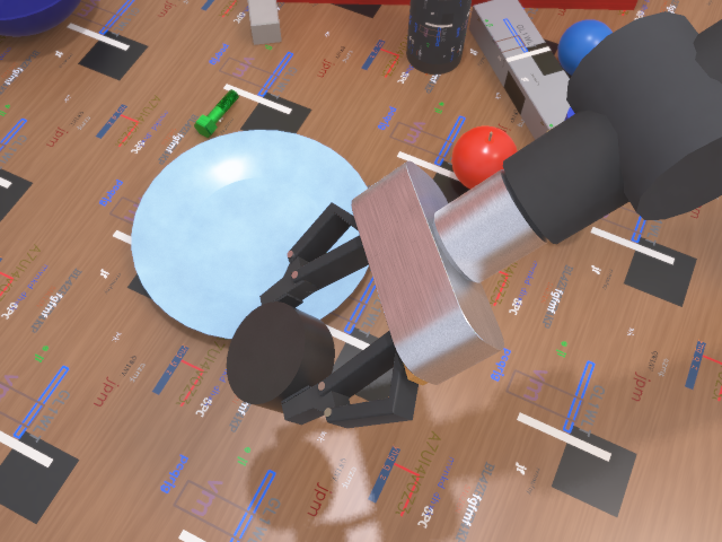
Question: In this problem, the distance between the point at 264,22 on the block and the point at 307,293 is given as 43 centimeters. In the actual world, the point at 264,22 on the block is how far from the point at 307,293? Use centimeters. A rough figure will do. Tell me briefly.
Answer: 43 centimeters

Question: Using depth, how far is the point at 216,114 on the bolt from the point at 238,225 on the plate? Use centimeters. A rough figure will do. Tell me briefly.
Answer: It comes to 12 centimeters.

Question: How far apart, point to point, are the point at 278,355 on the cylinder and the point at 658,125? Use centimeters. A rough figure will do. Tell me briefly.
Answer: I get 22 centimeters.

